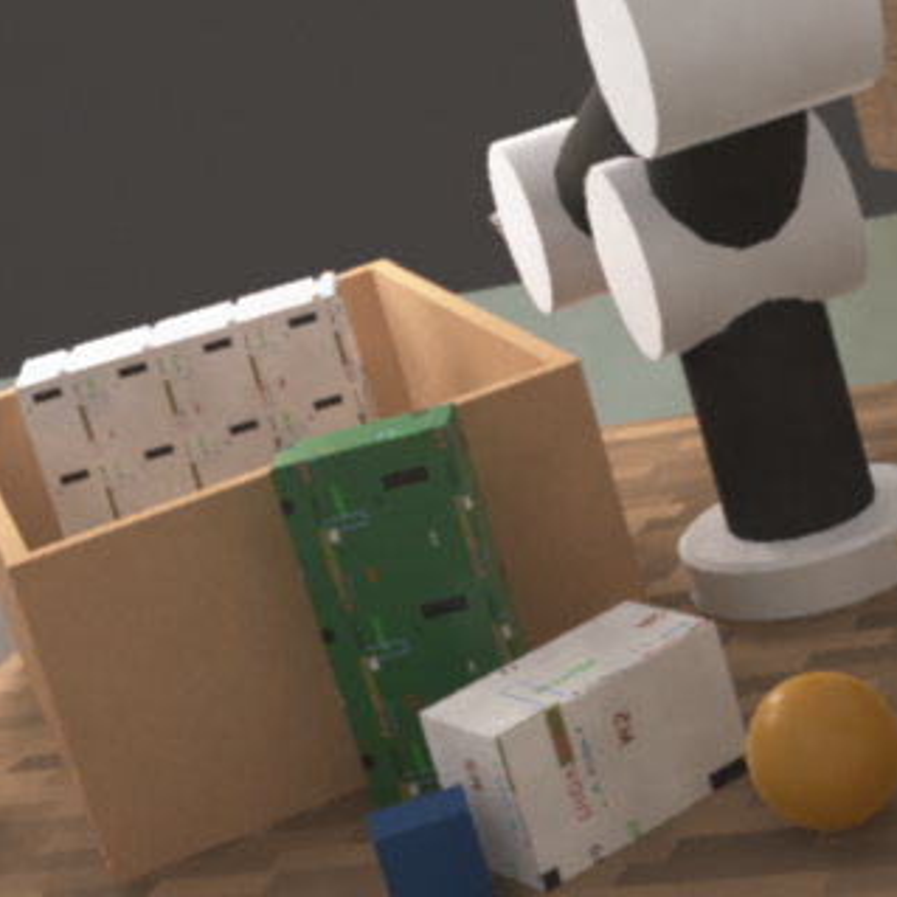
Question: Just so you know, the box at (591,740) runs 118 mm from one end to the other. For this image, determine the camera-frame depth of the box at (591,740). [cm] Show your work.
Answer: Physical span = 11.8 cm (as stated)
Edge pixels: (470, 809), (727, 669)
Apparent span = sqrt((727 - 470)^2 + (809 - 669)^2) = 293 px
Focal length: about 2600 px
Distance = focal length * physical span / apparent span = 2600 * 11.8 / 293 = 104.7 cm
